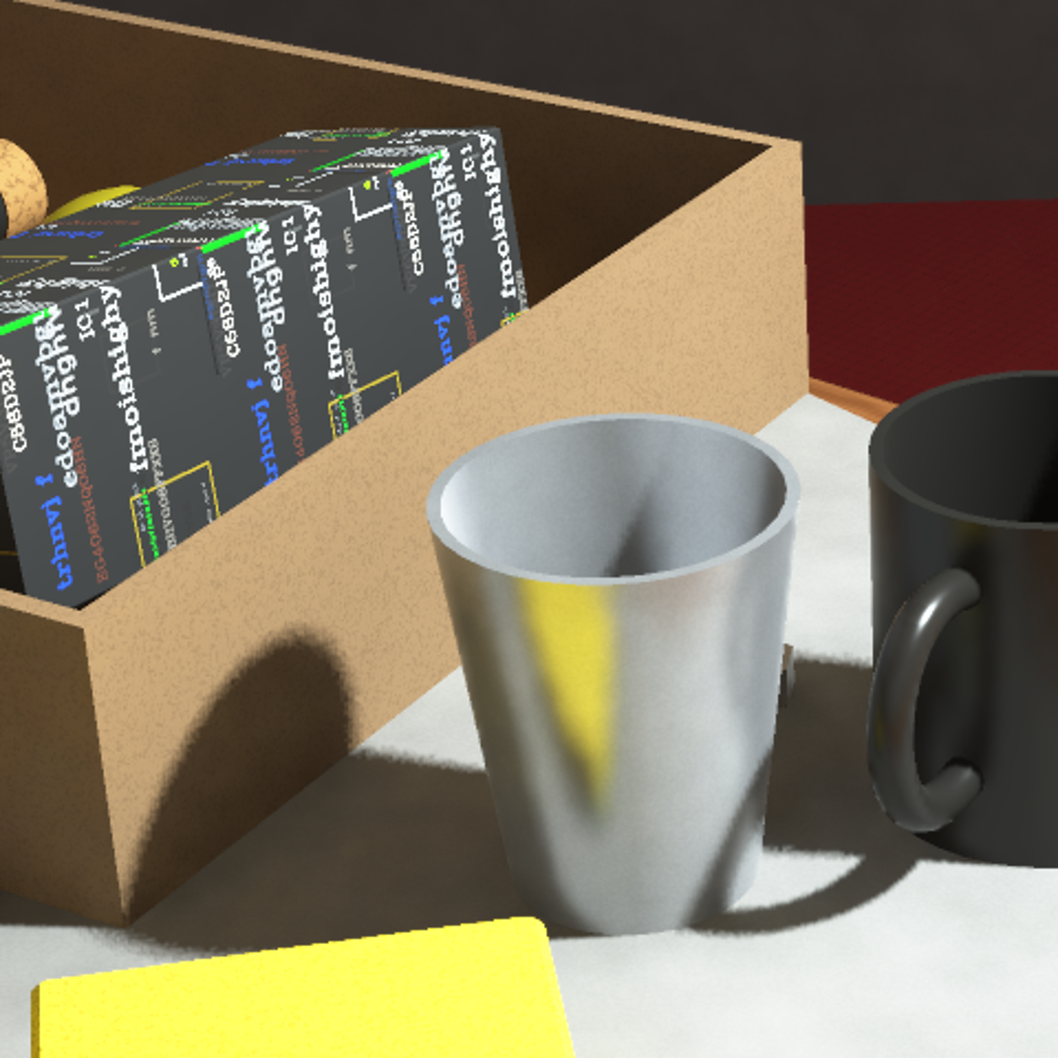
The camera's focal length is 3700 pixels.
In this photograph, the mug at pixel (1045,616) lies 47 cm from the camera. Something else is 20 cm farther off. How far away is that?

Going by the figure you gave, it's 67 cm.

